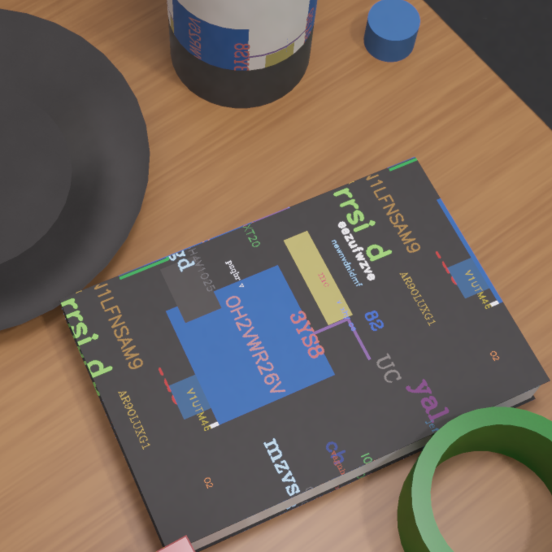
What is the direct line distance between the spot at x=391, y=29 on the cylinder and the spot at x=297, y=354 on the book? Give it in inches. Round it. Approximately 9 inches.
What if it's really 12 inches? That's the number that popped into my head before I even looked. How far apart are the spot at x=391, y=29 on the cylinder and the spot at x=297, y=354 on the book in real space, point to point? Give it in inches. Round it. Approximately 9 inches.
